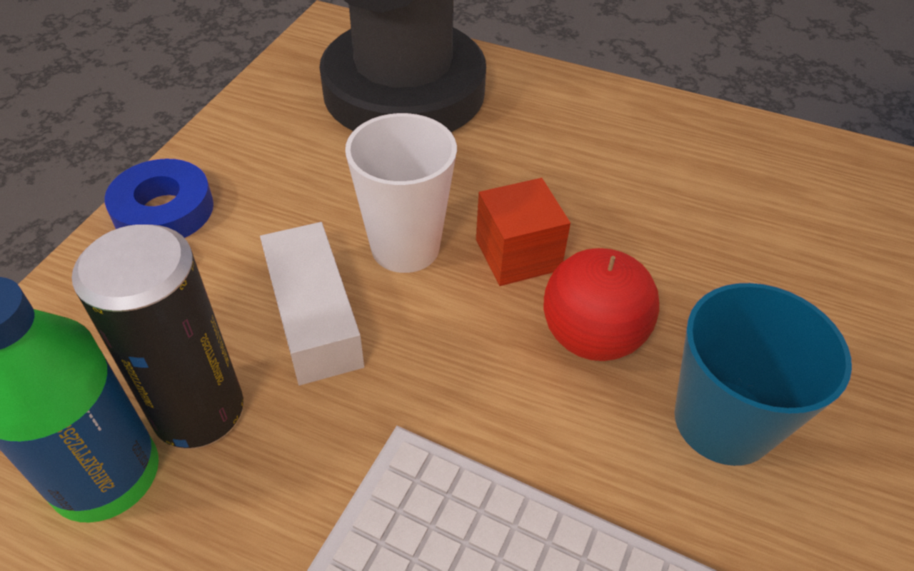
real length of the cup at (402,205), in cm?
10.4 cm end to end.
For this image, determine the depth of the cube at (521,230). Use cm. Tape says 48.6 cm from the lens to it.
The depth is 48.6 cm.
